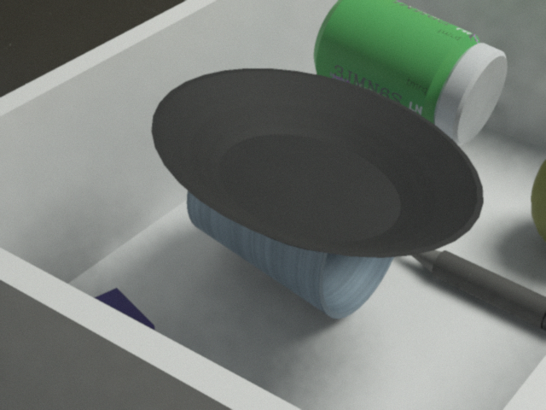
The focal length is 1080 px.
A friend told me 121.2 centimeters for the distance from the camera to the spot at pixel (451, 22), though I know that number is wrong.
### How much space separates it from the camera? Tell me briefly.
I'd estimate 69.5 centimeters.

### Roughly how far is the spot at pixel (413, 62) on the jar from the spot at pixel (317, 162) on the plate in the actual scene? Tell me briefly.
Close to 9.8 centimeters.

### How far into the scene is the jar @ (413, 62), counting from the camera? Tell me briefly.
It's roughly 57.4 centimeters from the lens.

